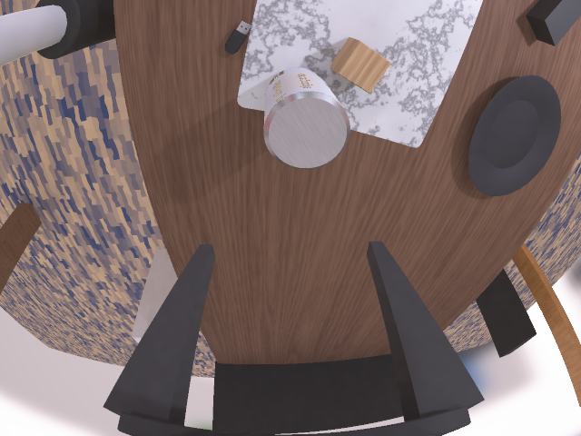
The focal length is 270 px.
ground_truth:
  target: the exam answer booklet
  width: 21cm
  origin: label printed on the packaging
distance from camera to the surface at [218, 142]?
~33.4cm

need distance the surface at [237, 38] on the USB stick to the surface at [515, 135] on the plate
~44.3cm

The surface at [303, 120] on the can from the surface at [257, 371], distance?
~96.3cm

